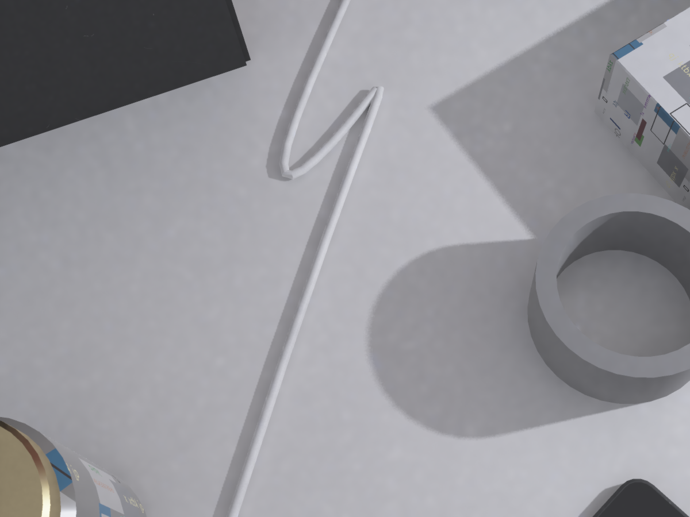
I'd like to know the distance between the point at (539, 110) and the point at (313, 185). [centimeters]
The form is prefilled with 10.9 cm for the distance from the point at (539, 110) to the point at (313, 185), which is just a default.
14
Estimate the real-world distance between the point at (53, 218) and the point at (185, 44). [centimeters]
12.9
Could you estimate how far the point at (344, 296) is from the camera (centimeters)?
51.4
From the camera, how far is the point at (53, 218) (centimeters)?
55.2
